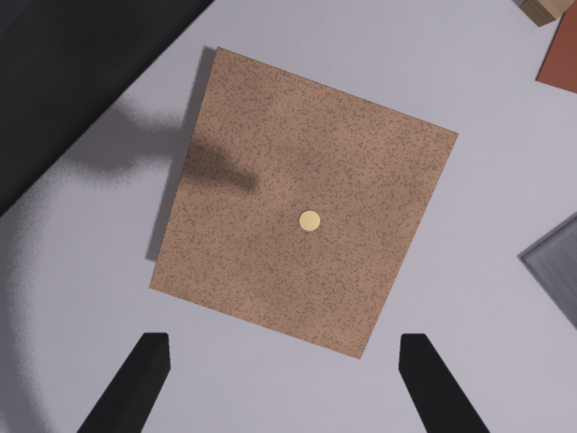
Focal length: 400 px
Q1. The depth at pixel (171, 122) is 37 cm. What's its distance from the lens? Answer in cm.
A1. That's 37 cm.

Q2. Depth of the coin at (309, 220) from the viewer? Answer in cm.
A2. The camera is 32 cm from the coin at (309, 220).

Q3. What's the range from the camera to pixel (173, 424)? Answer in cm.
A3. That's 44.2 cm.

